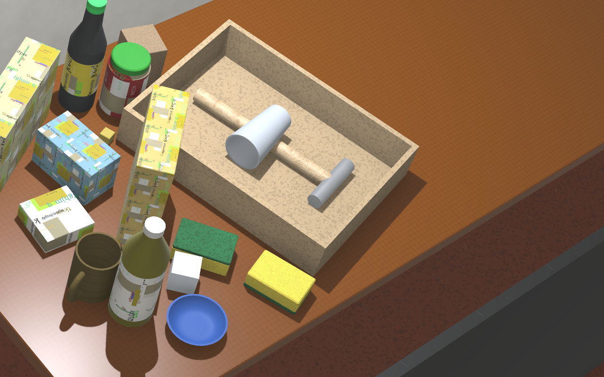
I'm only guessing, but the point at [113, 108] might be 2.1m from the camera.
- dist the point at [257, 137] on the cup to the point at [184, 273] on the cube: 0.3m.
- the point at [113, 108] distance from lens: 2.6m.
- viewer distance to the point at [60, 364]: 2.3m.
